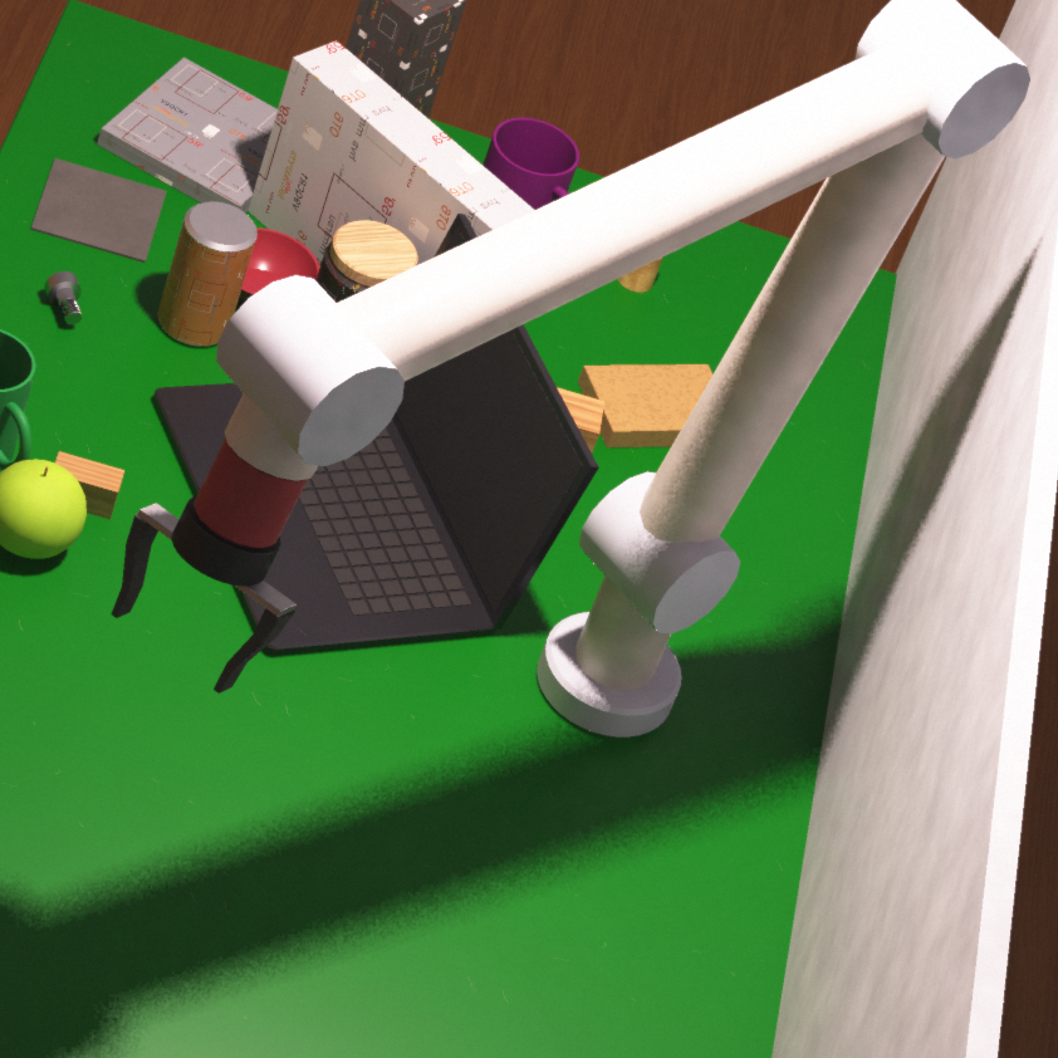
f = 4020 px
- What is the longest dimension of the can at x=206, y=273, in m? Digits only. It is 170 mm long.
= 0.17
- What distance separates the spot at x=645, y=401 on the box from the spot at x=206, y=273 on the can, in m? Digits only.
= 0.56
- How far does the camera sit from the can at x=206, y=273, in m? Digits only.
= 4.57
